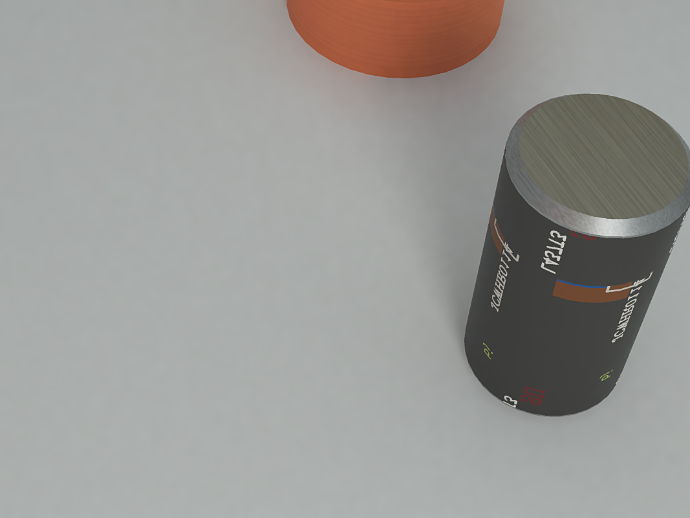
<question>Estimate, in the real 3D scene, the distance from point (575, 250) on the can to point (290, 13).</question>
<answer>0.273 metres</answer>
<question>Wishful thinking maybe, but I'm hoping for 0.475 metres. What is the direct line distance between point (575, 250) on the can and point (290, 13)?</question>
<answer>0.273 metres</answer>
